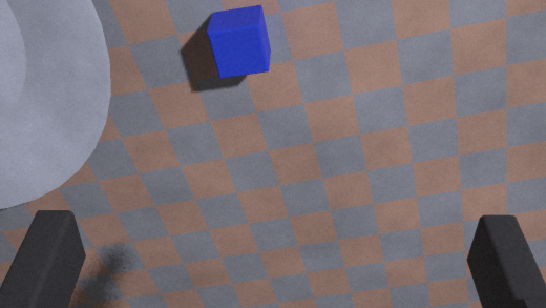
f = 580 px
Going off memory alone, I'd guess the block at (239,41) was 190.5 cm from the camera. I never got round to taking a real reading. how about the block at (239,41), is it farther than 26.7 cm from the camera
Yes.
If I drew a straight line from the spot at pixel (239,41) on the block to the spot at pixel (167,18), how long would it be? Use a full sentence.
The straight-line distance between the spot at pixel (239,41) on the block and the spot at pixel (167,18) is 5.4 cm.
